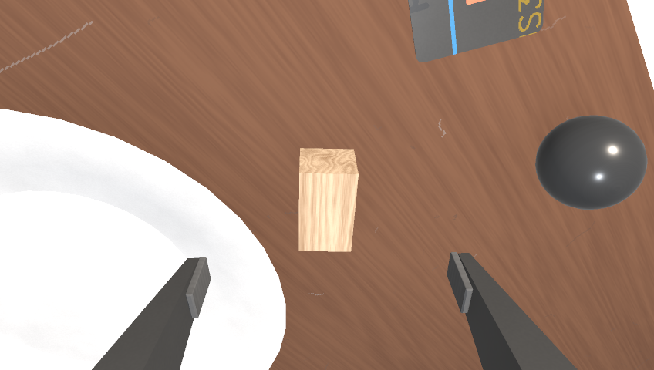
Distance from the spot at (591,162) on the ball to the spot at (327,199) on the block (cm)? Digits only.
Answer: 11.2
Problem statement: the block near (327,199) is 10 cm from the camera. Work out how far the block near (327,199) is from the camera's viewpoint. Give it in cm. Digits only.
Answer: 10
